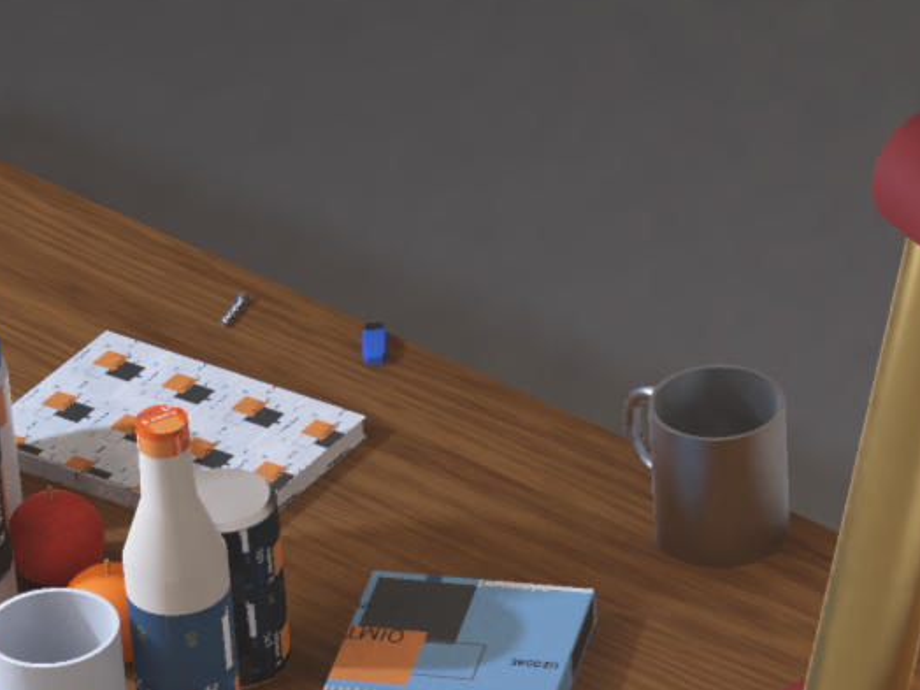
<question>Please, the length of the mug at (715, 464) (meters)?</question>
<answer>0.13</answer>
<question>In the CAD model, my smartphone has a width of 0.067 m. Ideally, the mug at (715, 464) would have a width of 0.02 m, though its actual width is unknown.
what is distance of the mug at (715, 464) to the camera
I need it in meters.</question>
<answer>3.93</answer>
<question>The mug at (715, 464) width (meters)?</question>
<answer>0.09</answer>
